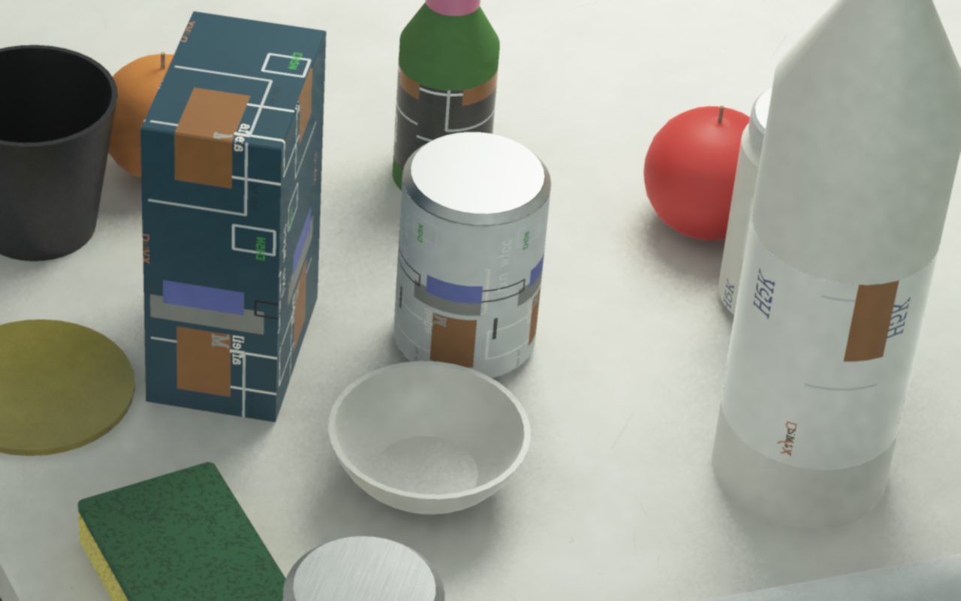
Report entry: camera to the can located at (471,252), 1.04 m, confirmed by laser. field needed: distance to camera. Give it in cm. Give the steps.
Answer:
Distance = 104.0 cm (as stated)
So the depth is 104.0 cm.
